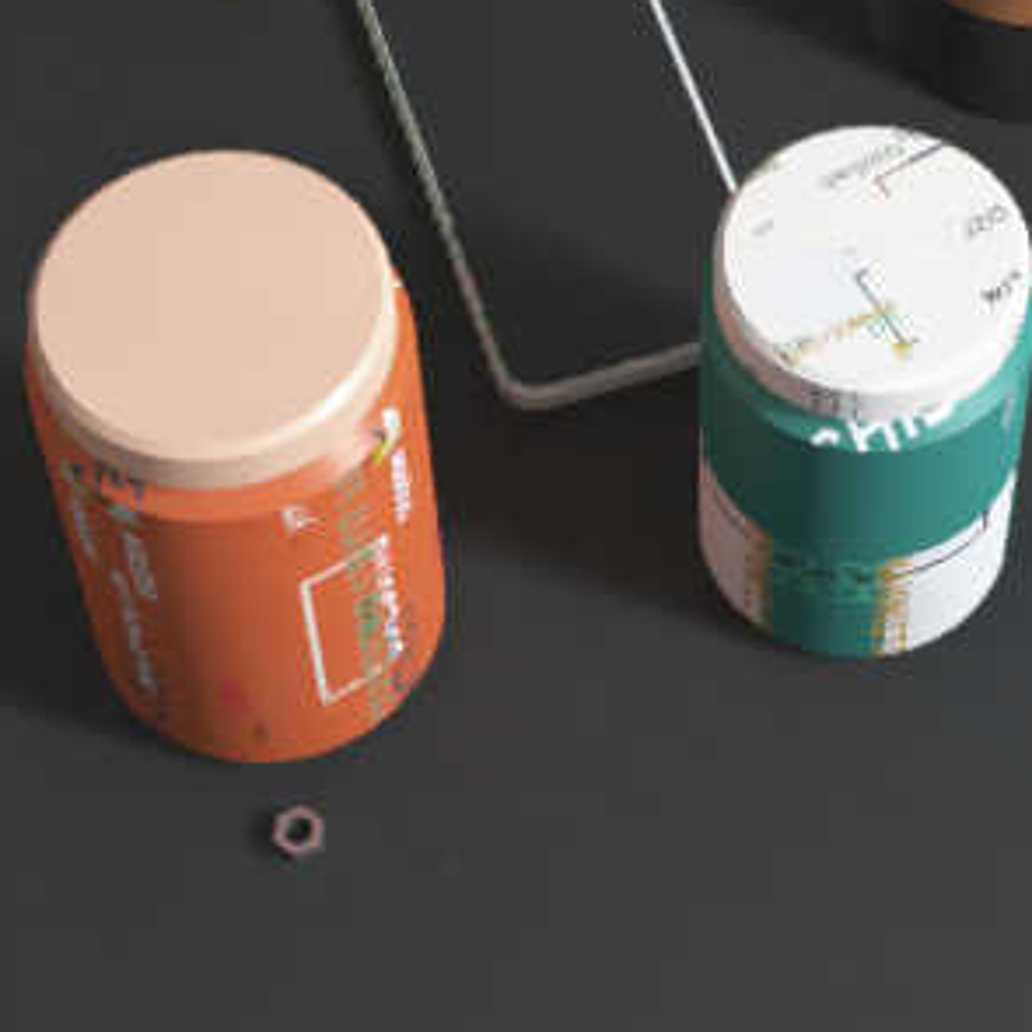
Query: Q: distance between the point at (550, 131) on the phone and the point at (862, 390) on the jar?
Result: The distance from the point at (550, 131) on the phone to the point at (862, 390) on the jar is 18.3 cm.
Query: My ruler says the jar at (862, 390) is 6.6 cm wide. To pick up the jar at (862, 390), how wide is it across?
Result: The jar at (862, 390) measures 6.6 cm across.
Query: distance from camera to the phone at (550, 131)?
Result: Along the camera's viewing axis, the phone at (550, 131) is 90.4 cm out.
